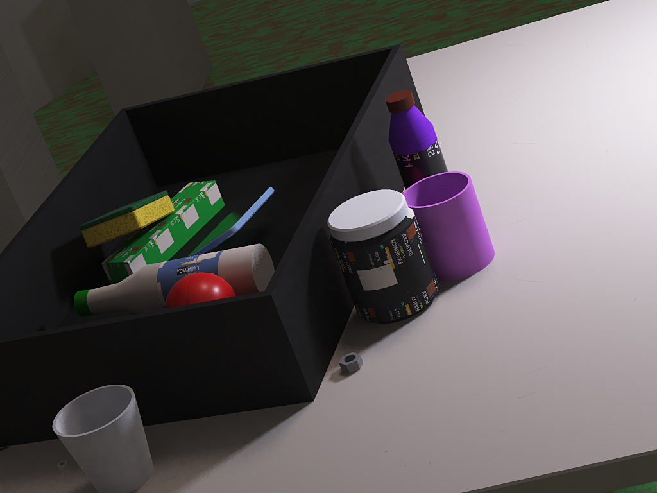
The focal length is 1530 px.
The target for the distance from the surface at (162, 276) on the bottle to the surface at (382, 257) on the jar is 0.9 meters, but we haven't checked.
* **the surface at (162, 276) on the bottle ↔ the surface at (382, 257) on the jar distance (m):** 0.3
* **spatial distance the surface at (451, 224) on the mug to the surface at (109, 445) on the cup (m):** 0.4
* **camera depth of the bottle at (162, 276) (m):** 1.7
